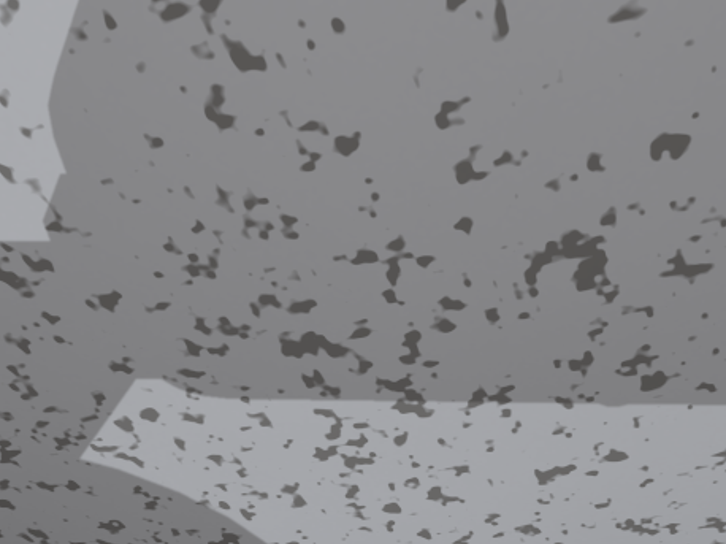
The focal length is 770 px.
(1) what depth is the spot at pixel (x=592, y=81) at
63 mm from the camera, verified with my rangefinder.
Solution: 63 mm
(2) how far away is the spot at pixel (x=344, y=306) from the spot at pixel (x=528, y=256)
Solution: 19 mm
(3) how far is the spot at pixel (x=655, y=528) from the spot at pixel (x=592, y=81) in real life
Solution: 66 mm
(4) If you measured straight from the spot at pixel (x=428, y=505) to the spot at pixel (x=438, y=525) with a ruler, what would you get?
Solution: 5 mm
